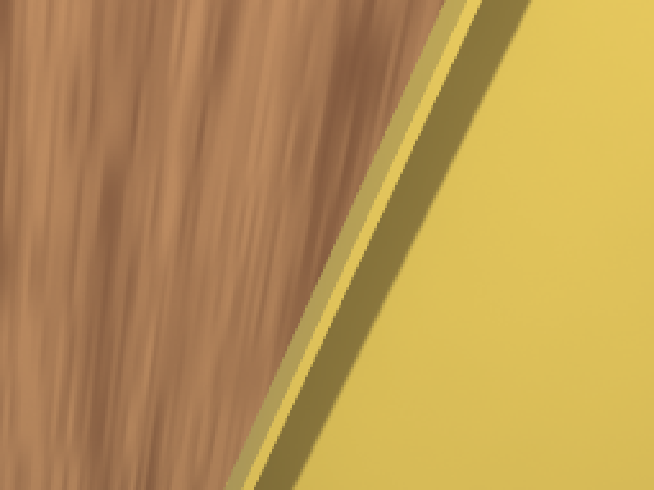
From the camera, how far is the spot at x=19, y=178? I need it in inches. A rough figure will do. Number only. 9
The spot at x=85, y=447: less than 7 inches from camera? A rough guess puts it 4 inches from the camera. no
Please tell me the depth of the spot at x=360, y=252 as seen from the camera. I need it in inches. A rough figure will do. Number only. 9
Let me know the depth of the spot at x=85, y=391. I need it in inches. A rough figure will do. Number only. 10
